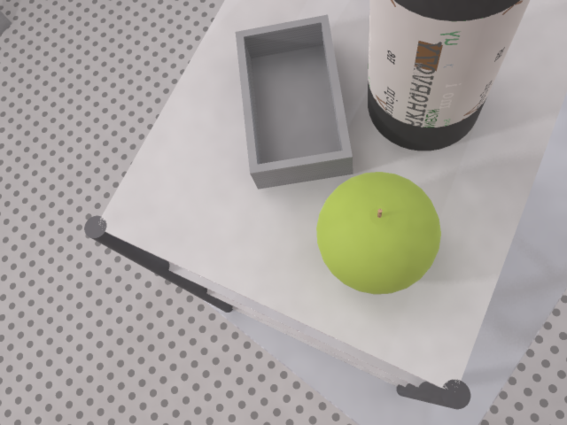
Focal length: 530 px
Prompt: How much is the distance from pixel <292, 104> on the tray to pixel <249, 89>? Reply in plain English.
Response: Roughly 1.7 inches in a straight line.

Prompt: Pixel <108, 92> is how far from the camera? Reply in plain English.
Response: That's 79.3 inches.

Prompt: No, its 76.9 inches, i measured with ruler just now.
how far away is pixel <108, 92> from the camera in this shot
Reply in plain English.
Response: Using the given value, 76.9 inches.

